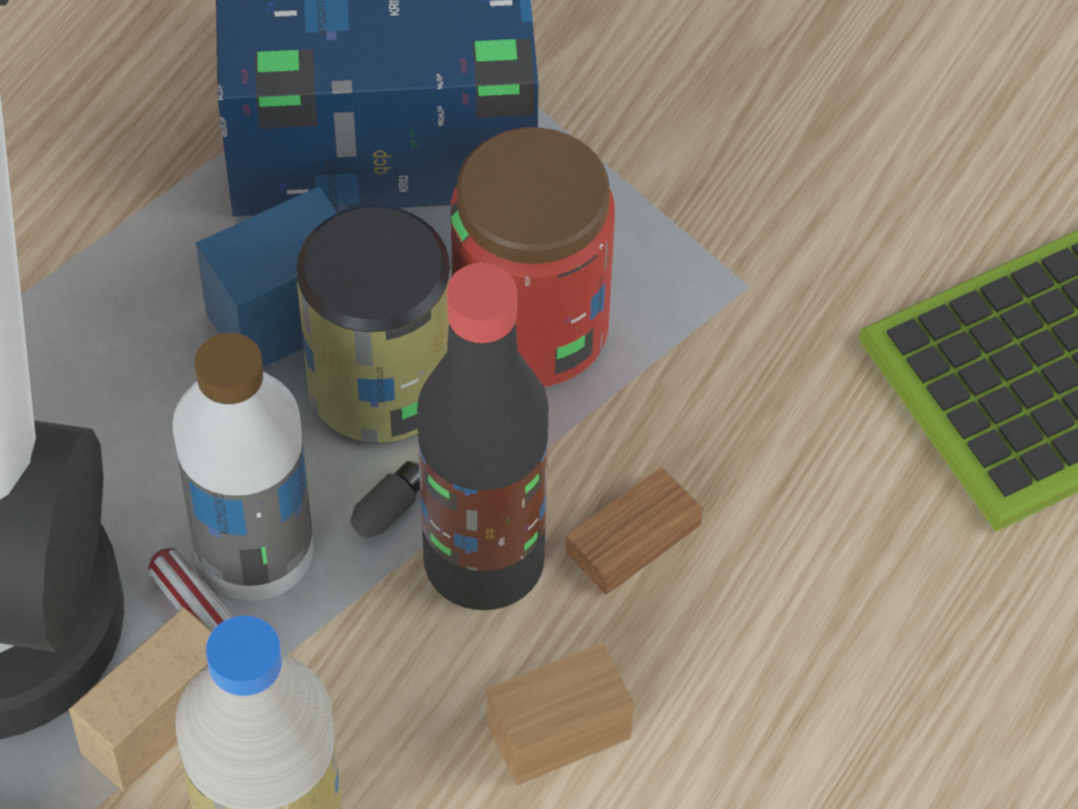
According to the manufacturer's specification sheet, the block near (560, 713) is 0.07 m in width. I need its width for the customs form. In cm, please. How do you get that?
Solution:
Actual size = 7.0 cm (as stated)
No estimate is needed, so the answer is 7.0 cm.
